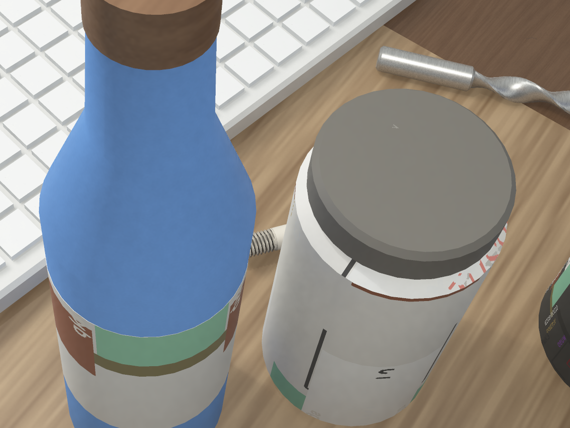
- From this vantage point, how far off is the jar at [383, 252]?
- 30.3 cm
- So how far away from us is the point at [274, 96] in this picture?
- 48.2 cm
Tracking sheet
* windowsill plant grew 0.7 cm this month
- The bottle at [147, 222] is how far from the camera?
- 26.2 cm
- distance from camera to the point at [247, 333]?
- 42.9 cm
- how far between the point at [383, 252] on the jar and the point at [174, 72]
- 10.2 cm
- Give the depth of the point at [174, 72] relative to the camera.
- 22.5 cm
